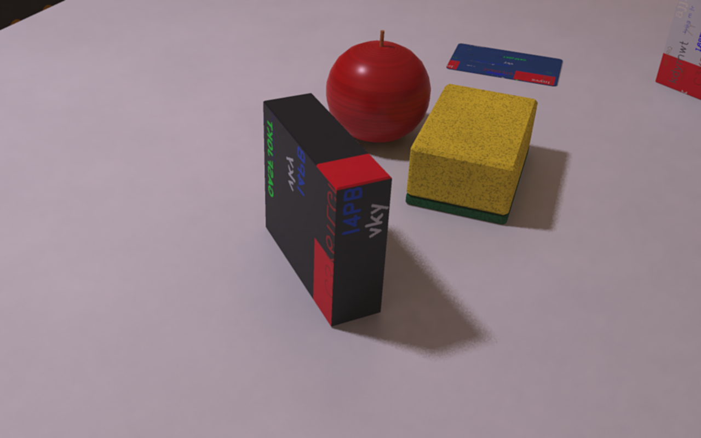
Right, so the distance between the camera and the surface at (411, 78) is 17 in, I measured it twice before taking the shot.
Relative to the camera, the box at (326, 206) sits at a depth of 12 in.
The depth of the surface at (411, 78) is 17 in.
